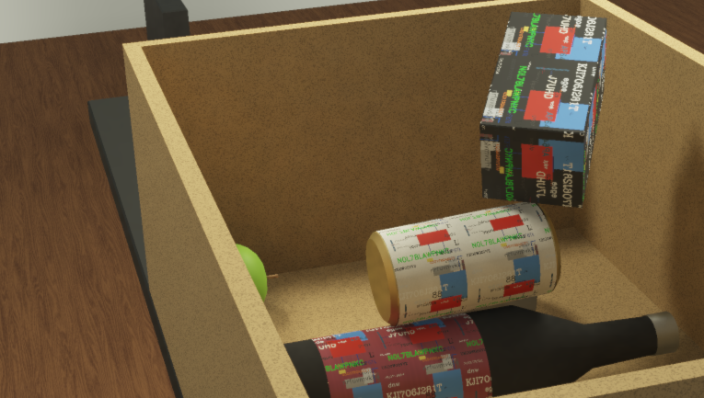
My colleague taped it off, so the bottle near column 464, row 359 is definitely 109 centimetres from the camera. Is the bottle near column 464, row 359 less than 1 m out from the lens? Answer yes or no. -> No
